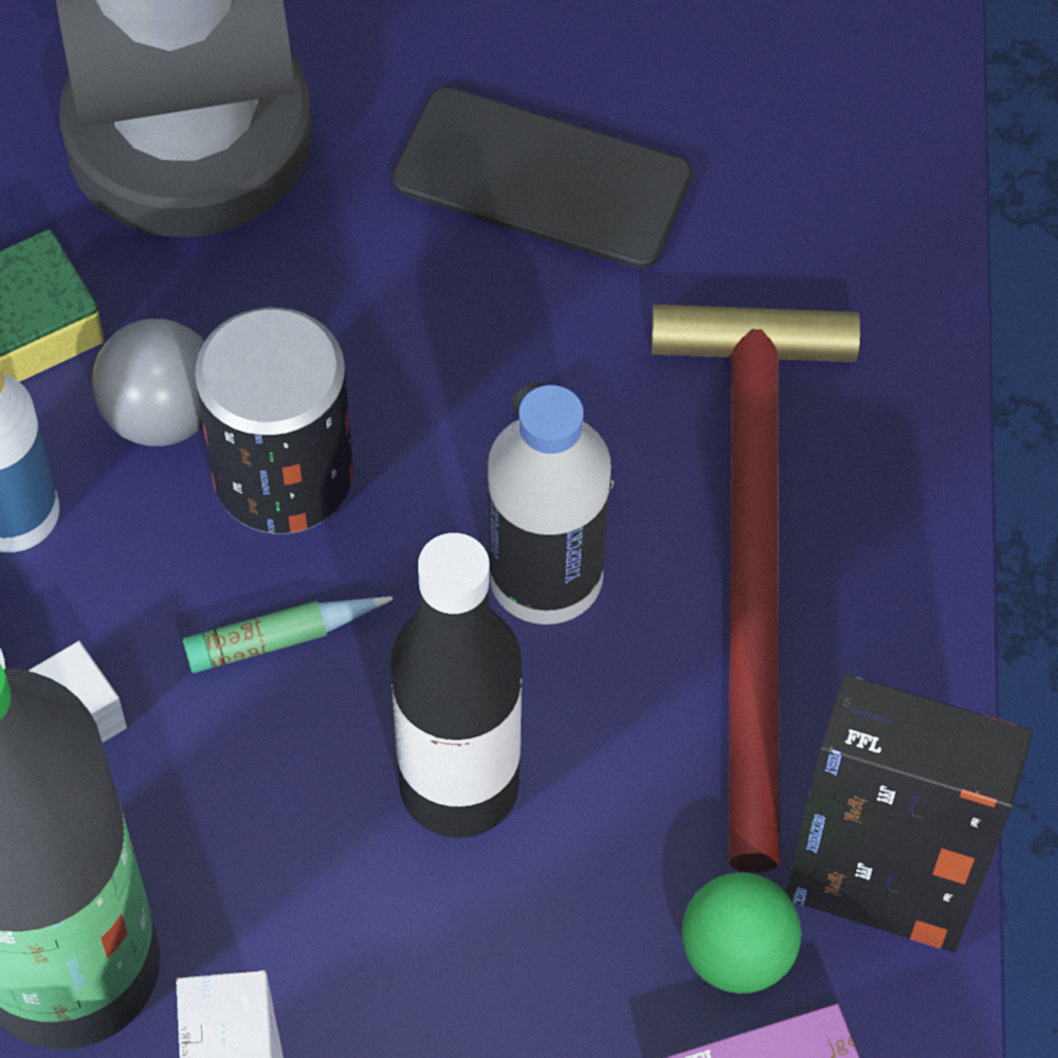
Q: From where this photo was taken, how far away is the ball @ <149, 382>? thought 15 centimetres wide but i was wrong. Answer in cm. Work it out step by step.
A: Physical span ≈ 5.4 cm
Edges: (92, 381), (195, 382)
Span in the image = √((195 - 92)² + (382 - 381)²) = 103 px
Focal length ≈ 2900 px
Depth = focal length × physical span / span in the image = 2900 × 5.4 / 103 = 152.0 cm
